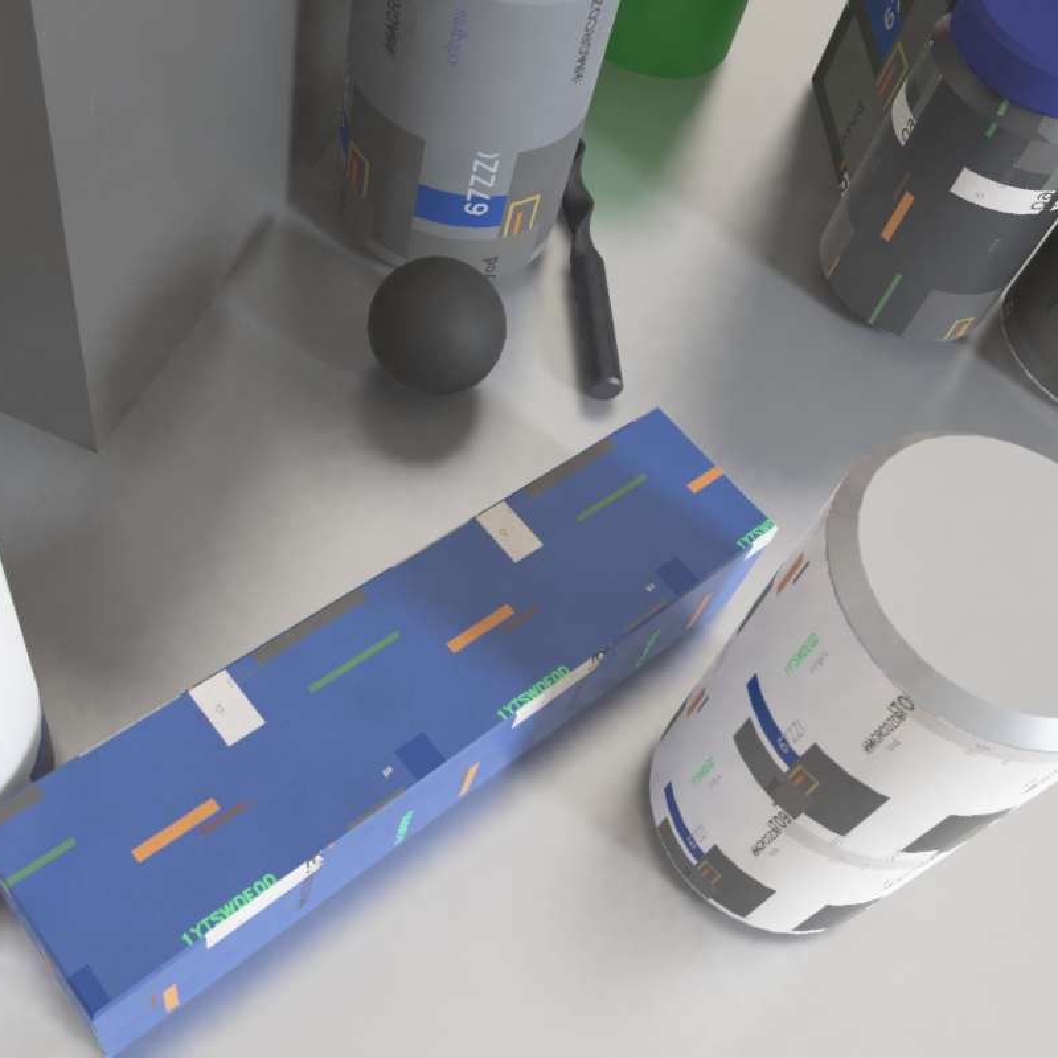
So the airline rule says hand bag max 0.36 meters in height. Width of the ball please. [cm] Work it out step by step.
Distance from the camera ≈ 35.0 cm
Edges: (368, 326), (505, 326)
Size in the image = 505 − 368 = 137 px
Focal length ≈ 1260 px
Physical size = distance from the camera × size in the image / focal length = 35.0 × 137 / 1260 = 3.8 cm
